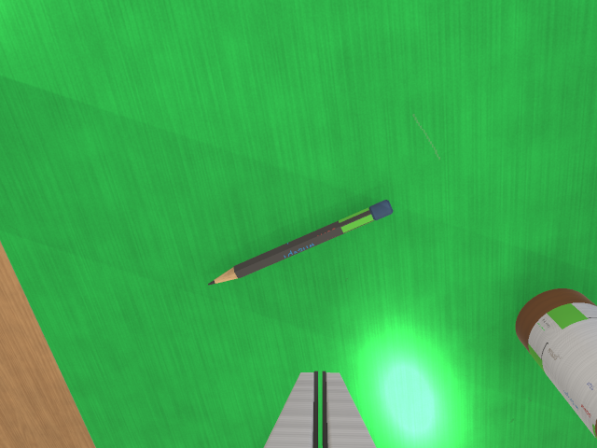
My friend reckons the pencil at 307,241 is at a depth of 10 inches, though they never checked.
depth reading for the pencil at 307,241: 8 inches
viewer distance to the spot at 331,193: 8 inches
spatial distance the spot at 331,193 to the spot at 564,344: 5 inches
